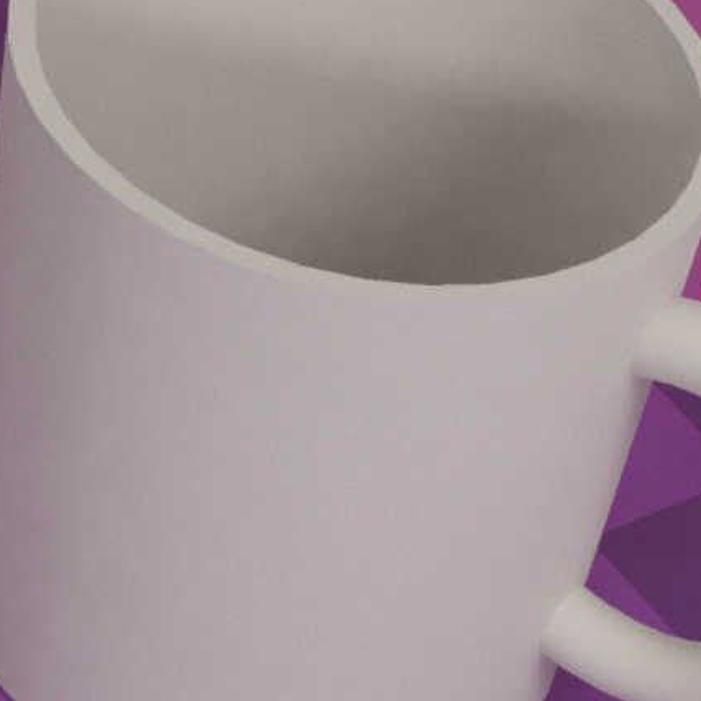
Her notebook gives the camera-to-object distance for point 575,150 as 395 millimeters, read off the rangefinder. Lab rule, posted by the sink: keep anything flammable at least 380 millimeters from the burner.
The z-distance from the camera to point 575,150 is 395 millimeters.
